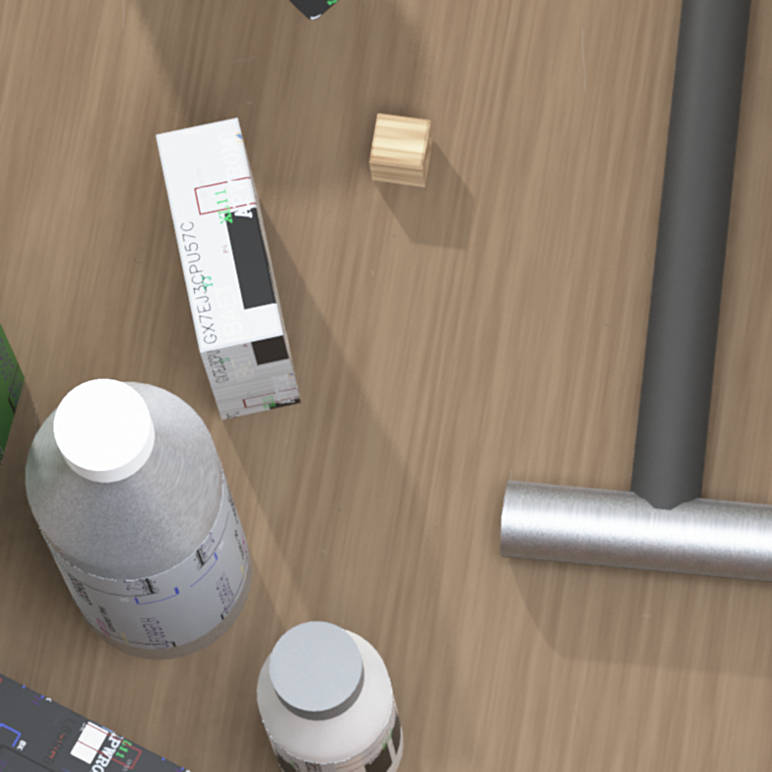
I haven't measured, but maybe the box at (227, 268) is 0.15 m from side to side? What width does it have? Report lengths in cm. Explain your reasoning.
Depth ≈ 153.2 cm
Edge pixels: (185, 278), (270, 260)
Apparent span = √((270 - 185)² + (278 - 260)²) = 87 px
Focal length ≈ 4500 px
Actual span = depth × apparent span / focal length = 153.2 × 87 / 4500 = 3.0 cm
